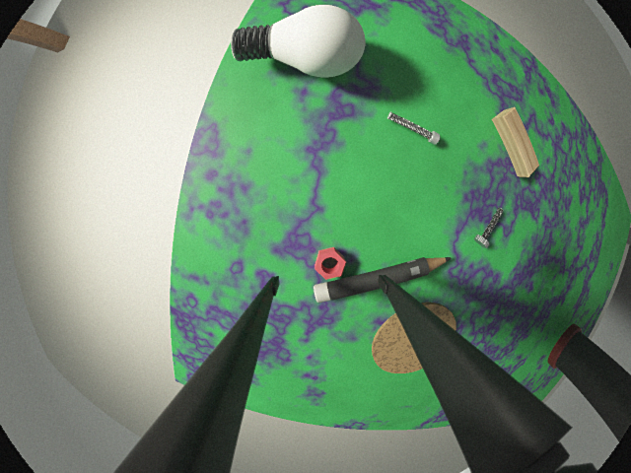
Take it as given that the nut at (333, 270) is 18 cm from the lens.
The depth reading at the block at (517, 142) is 14 cm.
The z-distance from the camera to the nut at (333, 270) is 18 cm.
